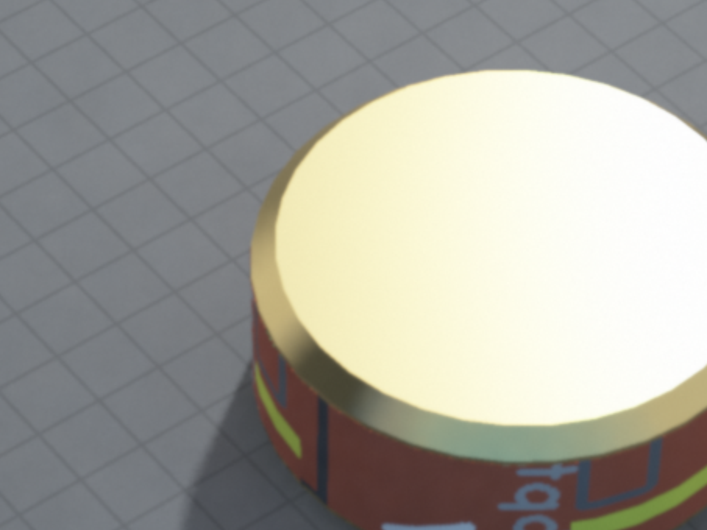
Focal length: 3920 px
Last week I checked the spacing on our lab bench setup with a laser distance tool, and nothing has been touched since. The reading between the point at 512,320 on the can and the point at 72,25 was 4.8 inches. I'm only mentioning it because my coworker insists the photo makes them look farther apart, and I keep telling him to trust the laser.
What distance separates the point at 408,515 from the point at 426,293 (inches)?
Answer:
1.3 inches
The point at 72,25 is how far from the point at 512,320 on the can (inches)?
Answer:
4.8 inches
